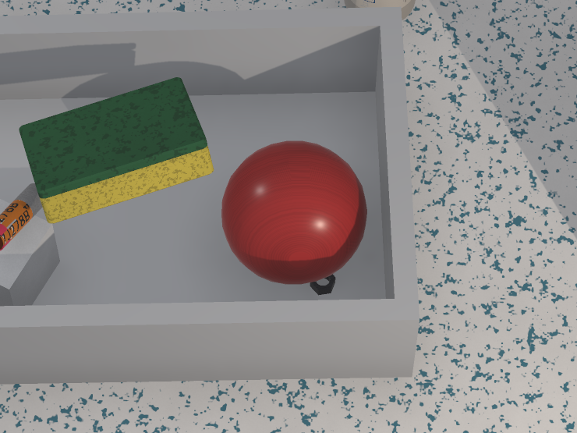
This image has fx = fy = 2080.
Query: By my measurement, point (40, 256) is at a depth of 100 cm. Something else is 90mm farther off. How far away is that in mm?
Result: That comes to 1090mm.
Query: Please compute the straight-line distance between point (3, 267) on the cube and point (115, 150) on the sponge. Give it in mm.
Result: 78mm
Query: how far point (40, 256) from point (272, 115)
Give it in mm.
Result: Straight line: 150mm.
